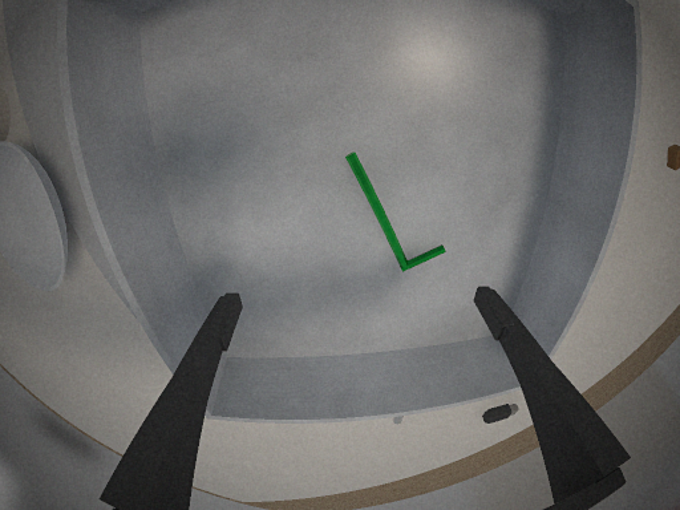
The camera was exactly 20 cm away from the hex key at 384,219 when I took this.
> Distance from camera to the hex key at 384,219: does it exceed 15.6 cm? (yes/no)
Yes
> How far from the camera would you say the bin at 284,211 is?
20 cm
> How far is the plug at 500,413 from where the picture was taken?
38.9 cm
